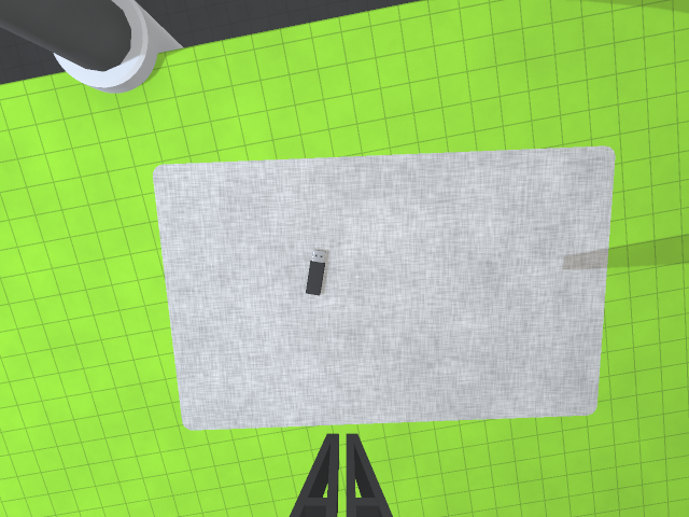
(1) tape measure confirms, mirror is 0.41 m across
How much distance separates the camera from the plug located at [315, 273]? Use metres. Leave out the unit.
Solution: 0.365
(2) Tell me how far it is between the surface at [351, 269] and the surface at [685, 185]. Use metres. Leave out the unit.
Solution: 0.347
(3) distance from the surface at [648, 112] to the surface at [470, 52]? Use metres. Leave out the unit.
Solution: 0.185
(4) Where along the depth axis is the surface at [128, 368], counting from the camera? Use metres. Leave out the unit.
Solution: 0.389
